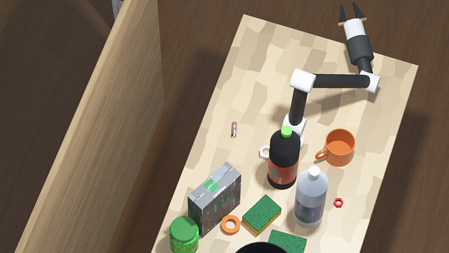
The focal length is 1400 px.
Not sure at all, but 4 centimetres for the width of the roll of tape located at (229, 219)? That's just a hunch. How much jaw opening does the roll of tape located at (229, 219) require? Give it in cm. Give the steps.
Depth ≈ 410.9 cm
Edge pixels: (221, 224), (240, 224)
Apparent span = 240 - 221 = 19 px
Physical span = depth × apparent span / focal length = 410.9 × 19 / 1400 = 5.6 cm
